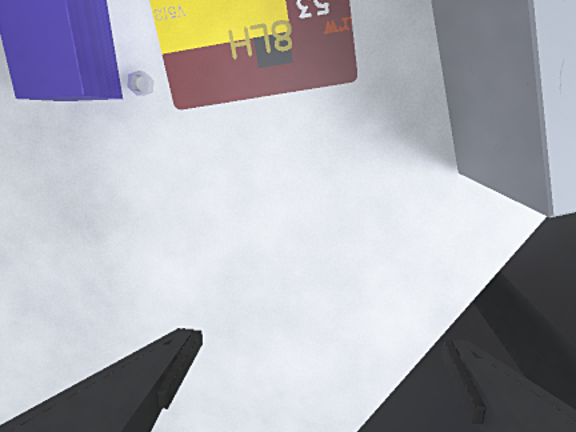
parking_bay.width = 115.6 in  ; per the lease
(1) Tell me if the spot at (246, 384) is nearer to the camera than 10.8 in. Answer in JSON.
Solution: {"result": true}
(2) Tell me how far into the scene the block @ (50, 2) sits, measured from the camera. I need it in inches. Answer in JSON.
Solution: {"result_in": 6}
